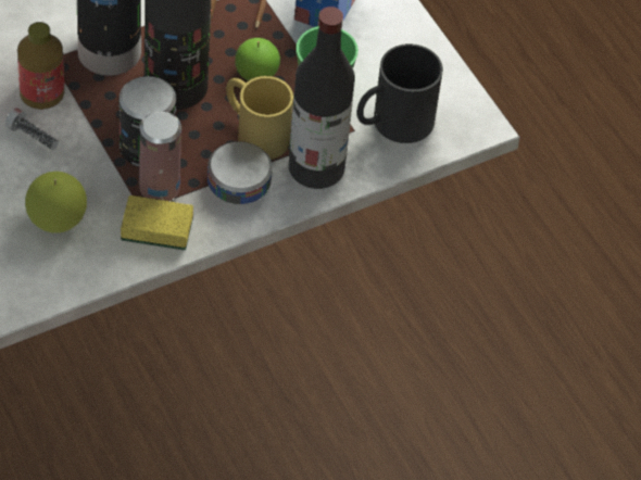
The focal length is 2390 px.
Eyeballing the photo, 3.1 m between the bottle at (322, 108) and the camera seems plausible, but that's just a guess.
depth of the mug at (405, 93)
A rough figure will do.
The distance from the camera to the mug at (405, 93) is 3.1 m.

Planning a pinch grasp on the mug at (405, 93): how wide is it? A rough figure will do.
The mug at (405, 93) has a width of 0.1 m.

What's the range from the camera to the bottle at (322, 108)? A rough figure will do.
The distance between the lens and the bottle at (322, 108) is 3 m.

